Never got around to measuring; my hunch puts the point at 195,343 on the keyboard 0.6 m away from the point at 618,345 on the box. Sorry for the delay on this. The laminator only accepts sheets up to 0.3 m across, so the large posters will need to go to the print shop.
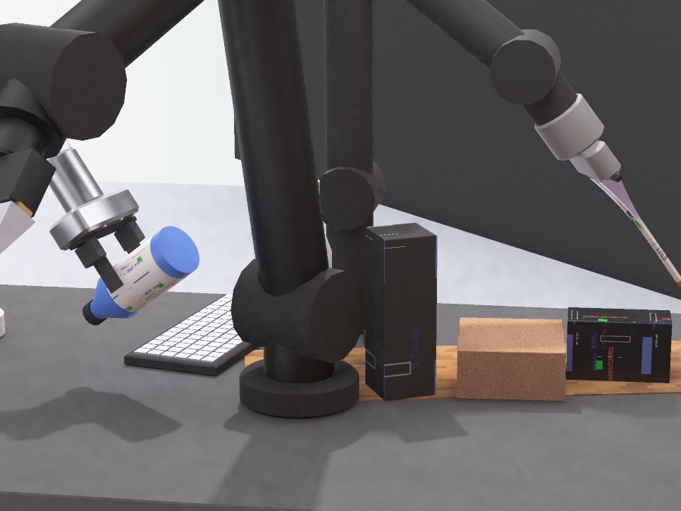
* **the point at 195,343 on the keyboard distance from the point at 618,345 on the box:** 0.5 m.
